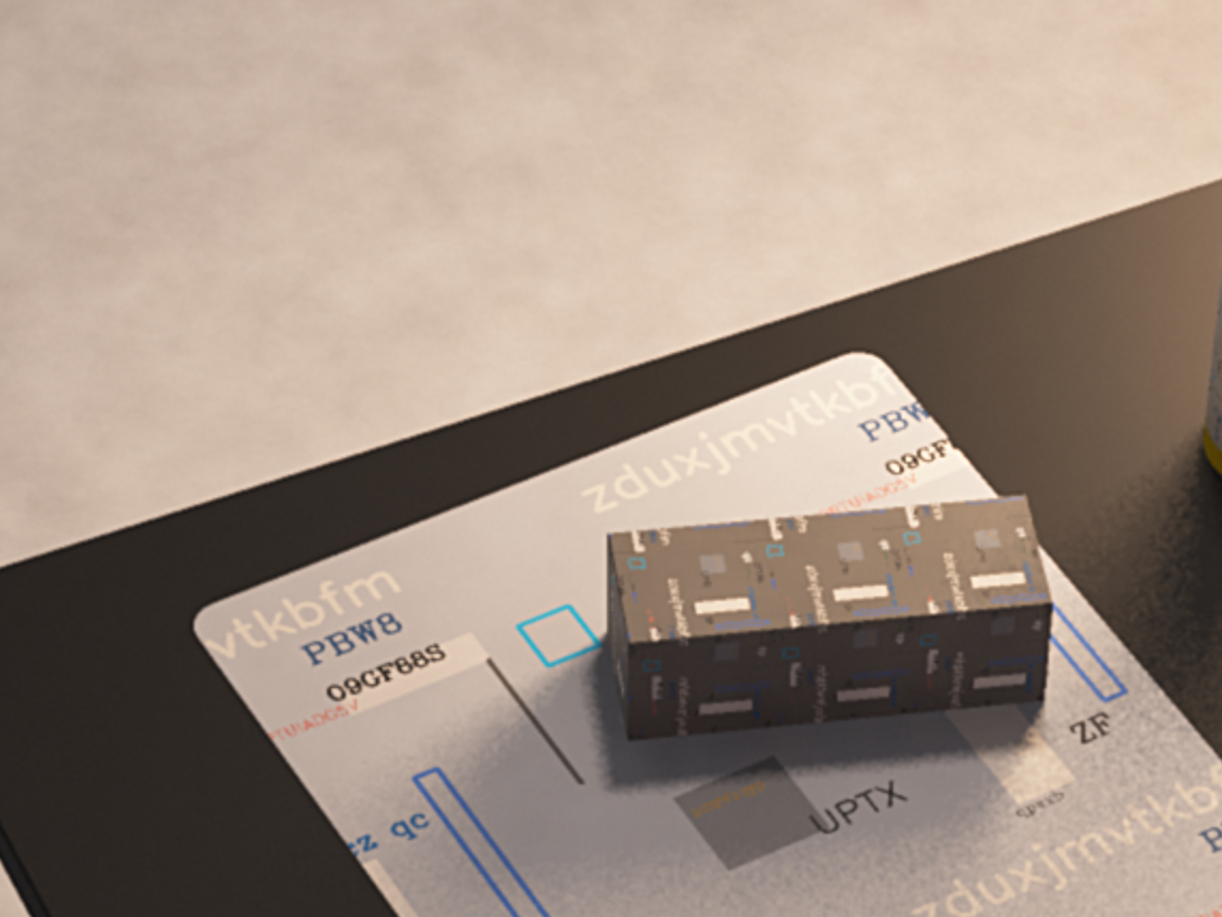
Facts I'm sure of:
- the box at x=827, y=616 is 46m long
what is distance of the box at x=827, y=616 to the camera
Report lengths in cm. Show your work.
46m can't be right, so I'll go by the picture.
Physical span ~ 20.4 cm
Opposite edges: (610, 637), (1050, 597)
Span in the image = sqrt((1050 - 610)**2 + (637 - 597)**2) = 442 px
Focal length ~ 6010 px
Distance from the camera = focal length * physical span / span in the image = 6010 * 20.4 / 442 = 277.4 cm
